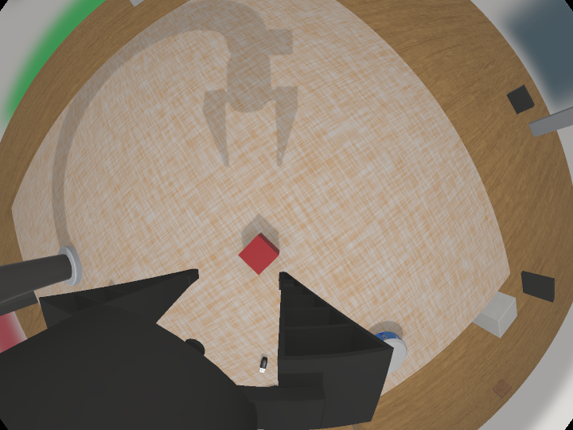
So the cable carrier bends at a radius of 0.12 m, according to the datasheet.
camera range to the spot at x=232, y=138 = 0.318 m
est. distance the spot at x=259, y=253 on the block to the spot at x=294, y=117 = 0.211 m
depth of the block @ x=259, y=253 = 0.28 m
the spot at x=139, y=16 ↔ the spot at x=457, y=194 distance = 2.993 m
